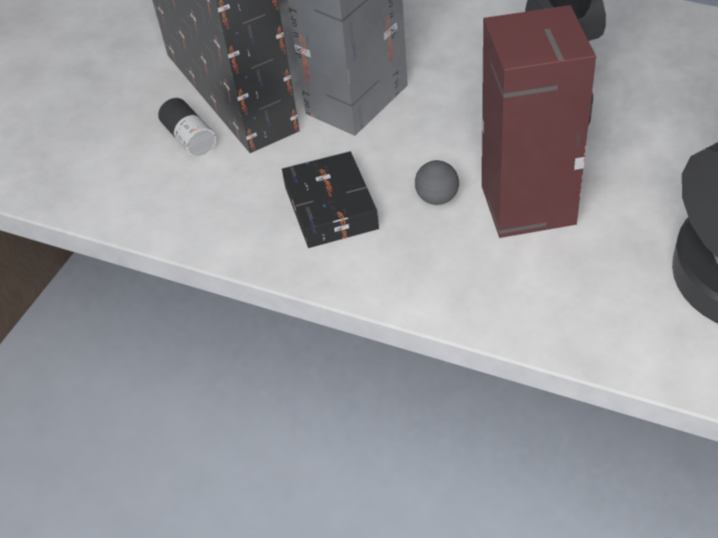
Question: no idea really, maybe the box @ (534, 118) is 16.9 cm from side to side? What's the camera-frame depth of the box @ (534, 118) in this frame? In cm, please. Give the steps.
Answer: Real size ≈ 9.5 cm
Edge pixels: (482, 120), (588, 122)
Size in pixels = sqrt((588 - 482)^2 + (122 - 120)^2) = 106 px
Focal length ≈ 1040 px
Depth = focal length * real size / size in pixels = 1040 * 9.5 / 106 = 93.2 cm
